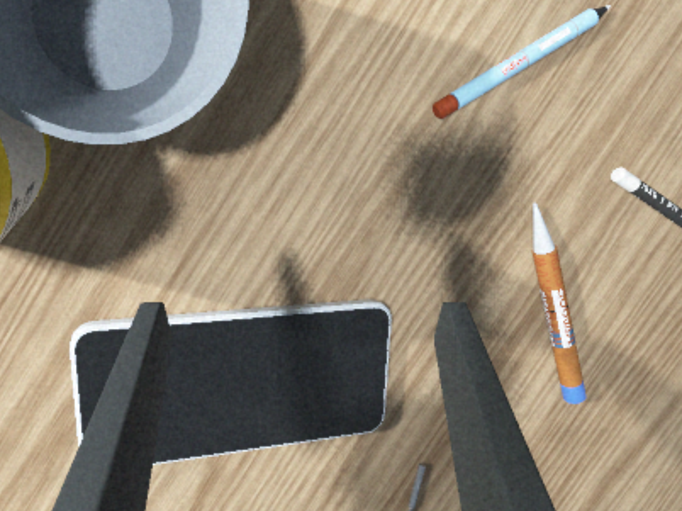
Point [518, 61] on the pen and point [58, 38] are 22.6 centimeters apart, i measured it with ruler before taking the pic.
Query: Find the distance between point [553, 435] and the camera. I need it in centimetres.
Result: about 40.8 centimeters
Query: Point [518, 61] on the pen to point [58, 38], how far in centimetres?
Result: 22.6 centimeters
